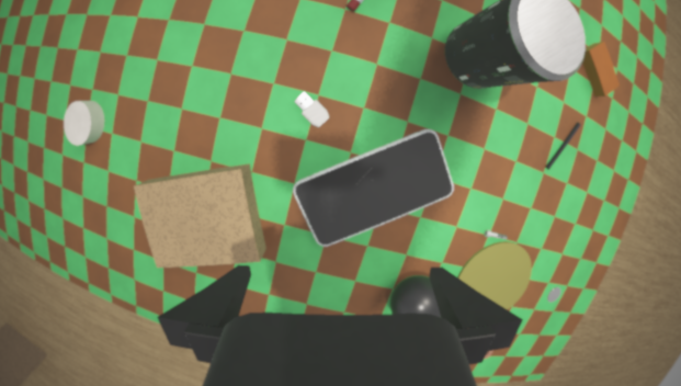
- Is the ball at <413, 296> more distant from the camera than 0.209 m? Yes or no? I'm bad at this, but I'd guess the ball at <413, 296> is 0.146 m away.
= yes
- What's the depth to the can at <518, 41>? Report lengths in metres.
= 0.145
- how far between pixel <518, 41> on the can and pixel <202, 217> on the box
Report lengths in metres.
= 0.278
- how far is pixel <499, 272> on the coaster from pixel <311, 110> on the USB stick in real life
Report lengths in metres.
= 0.268
